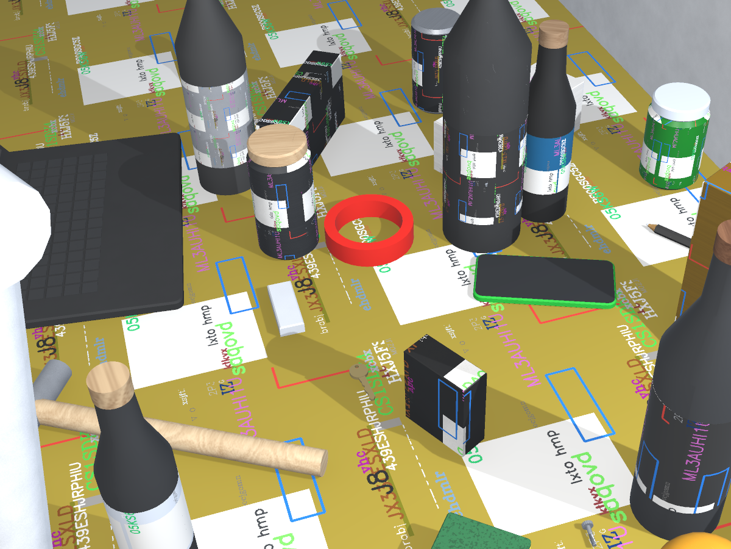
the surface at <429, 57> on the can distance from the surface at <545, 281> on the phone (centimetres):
36.6
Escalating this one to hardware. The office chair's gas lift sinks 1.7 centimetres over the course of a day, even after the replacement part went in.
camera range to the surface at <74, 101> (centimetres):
145
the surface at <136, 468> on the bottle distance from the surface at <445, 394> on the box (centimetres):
28.6
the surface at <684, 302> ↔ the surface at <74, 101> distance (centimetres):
86.7
